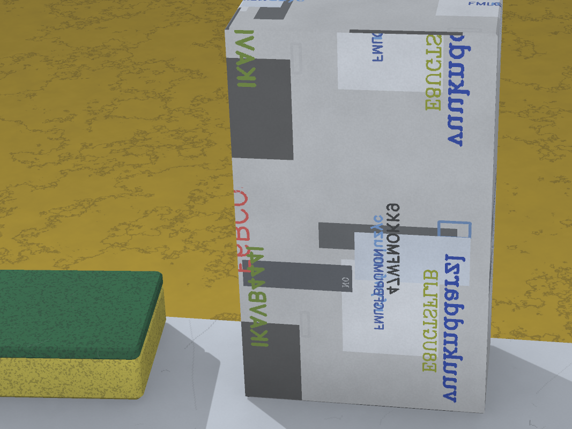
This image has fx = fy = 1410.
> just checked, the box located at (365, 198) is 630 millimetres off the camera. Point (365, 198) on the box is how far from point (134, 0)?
I get 3299 millimetres.
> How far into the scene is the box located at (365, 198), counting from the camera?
That's given as 630 millimetres.
